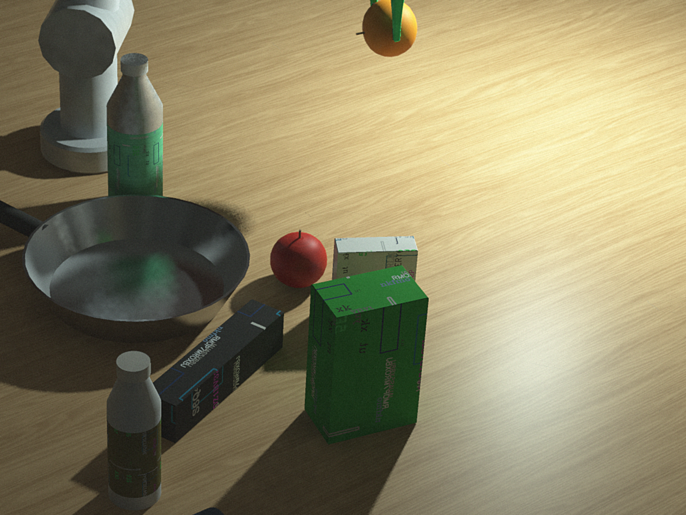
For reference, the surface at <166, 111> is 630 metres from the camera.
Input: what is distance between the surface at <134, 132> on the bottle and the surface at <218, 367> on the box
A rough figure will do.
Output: 0.3 metres.
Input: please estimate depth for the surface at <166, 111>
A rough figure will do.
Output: Roughly 2.3 metres. The 630 metres figure must have the wrong number or unit.
